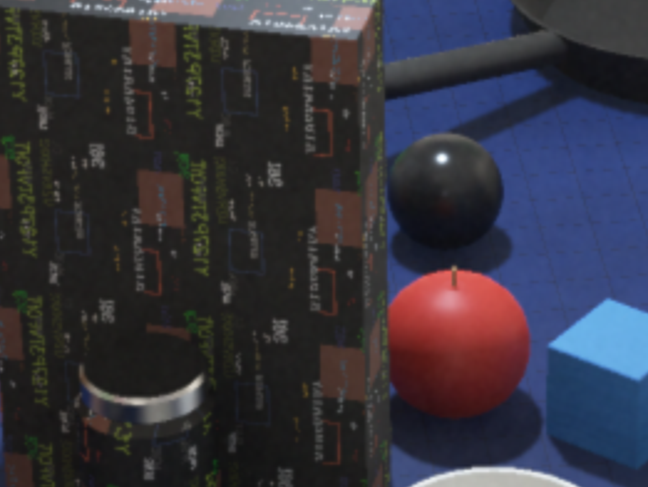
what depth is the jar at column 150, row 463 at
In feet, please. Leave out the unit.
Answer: 5.7
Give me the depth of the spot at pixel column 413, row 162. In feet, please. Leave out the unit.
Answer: 6.7
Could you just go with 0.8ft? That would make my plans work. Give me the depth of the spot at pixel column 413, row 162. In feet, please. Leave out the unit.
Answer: 6.7
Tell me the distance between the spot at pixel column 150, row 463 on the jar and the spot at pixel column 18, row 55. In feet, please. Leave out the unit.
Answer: 0.7
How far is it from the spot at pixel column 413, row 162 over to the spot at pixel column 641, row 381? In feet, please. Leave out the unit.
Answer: 0.8
